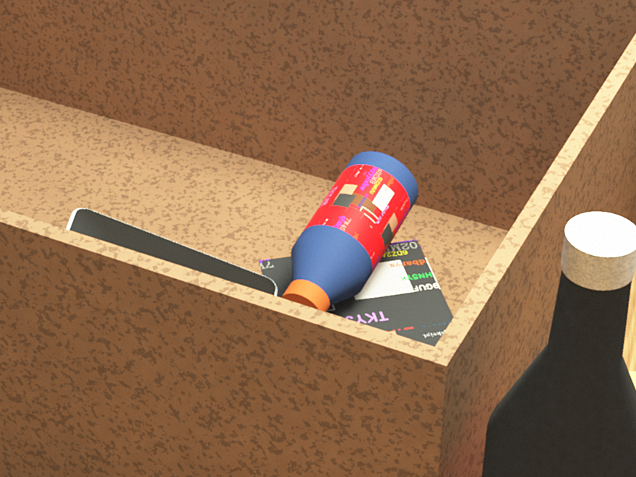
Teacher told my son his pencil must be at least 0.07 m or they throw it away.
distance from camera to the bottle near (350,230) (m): 0.939
